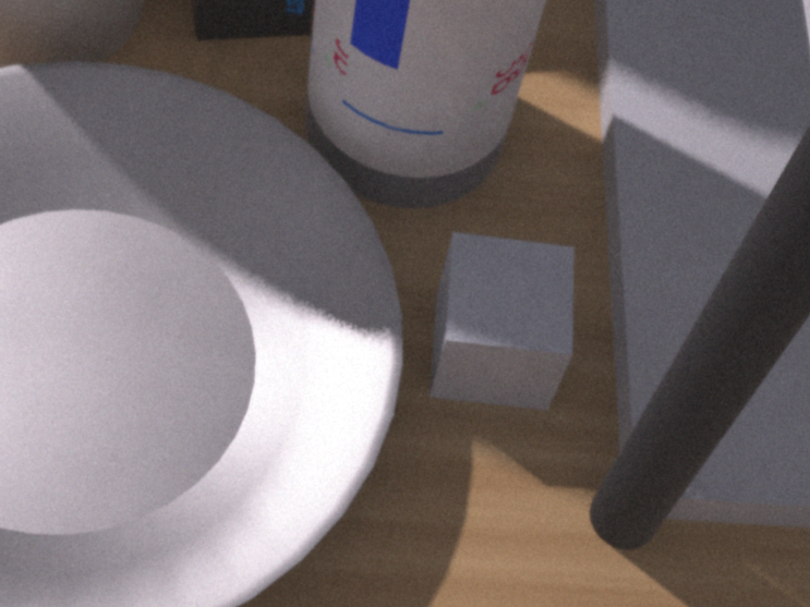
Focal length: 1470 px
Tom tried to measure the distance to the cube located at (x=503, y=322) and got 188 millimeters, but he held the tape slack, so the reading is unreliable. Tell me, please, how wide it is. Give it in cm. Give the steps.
Depth: about 35.1 cm
Edges: (435, 313), (571, 329)
Span in the image = sqrt((571 - 435)^2 + (329 - 313)^2) = 137 px
Real span = depth * span in the image / focal length = 35.1 * 137 / 1470 = 3.3 cm
